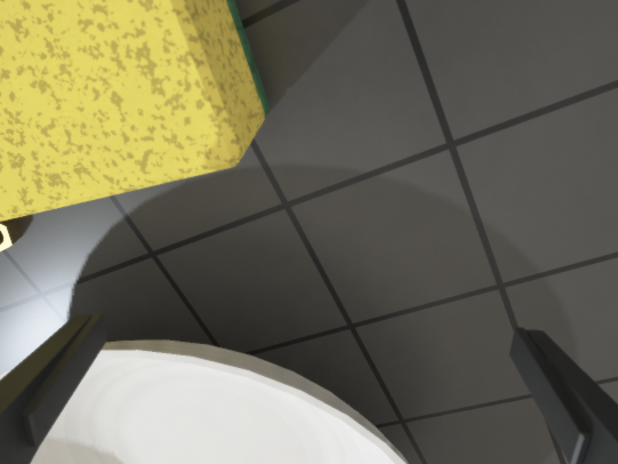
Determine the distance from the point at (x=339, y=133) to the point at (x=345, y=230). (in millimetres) 33
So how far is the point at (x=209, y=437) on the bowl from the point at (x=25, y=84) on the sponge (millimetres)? 165
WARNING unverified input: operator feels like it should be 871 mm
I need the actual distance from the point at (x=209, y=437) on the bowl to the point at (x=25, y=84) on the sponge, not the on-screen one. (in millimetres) 165
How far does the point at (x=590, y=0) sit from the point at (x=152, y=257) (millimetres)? 150
